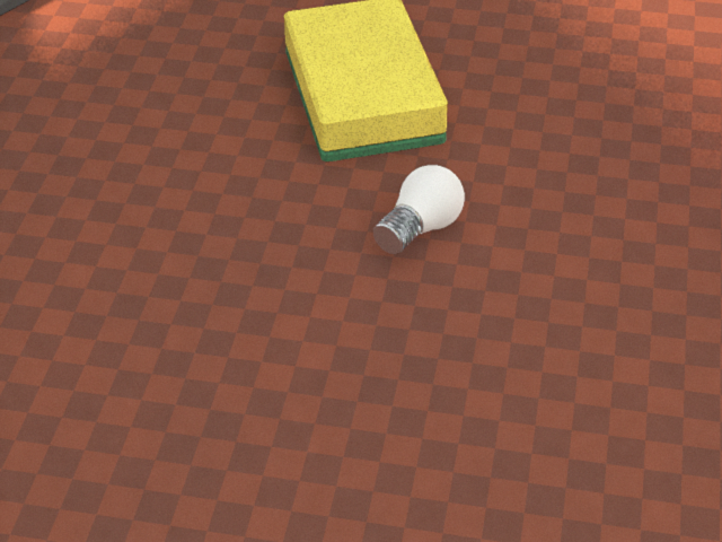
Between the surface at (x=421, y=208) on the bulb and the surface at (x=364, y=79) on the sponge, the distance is 3.8 inches.
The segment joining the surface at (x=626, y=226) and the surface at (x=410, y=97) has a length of 4.9 inches.
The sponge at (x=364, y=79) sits 27.6 inches from the camera.
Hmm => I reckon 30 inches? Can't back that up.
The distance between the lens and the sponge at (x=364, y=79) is 27.6 inches.
